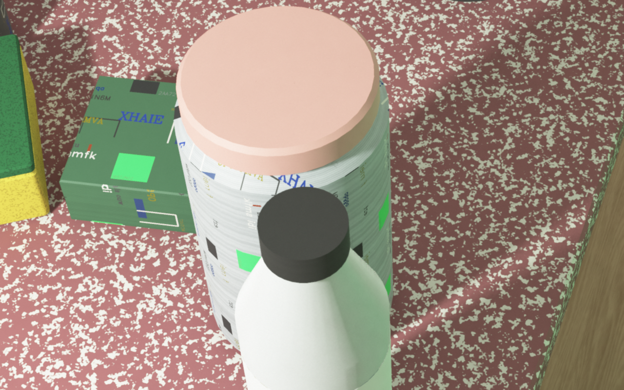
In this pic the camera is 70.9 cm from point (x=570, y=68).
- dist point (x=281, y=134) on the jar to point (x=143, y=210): 17.2 cm
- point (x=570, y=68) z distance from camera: 70.9 cm
